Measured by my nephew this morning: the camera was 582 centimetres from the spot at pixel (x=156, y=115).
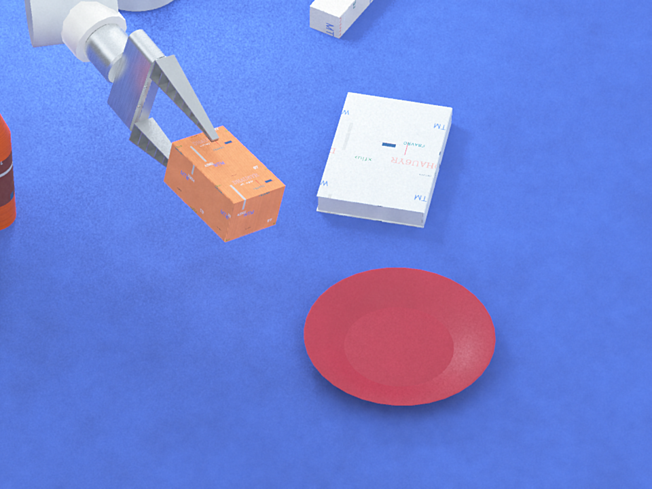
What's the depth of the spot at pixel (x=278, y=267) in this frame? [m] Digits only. 5.54
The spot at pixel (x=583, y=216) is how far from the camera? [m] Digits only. 5.65
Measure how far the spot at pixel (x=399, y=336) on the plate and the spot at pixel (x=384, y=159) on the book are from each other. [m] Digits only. 0.41
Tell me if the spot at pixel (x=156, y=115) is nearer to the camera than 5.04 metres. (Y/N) N.
